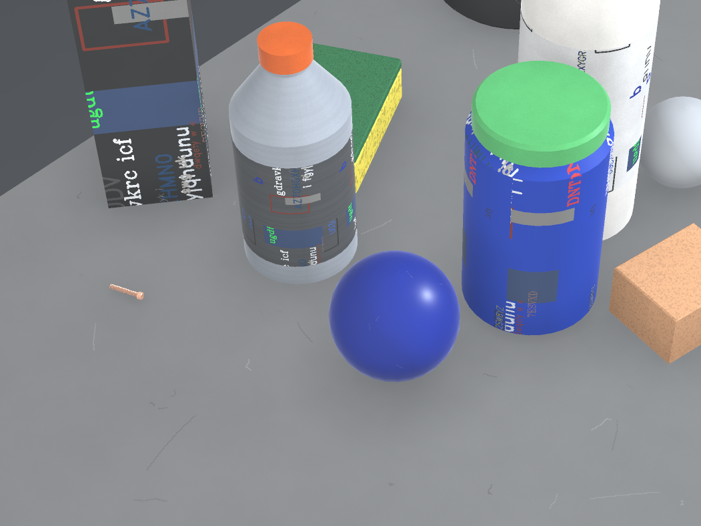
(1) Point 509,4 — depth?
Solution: 1.095 meters
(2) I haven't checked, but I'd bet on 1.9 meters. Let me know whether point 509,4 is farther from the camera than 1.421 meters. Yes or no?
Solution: no
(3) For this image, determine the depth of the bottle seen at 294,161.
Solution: 0.881 meters
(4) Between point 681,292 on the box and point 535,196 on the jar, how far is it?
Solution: 0.115 meters
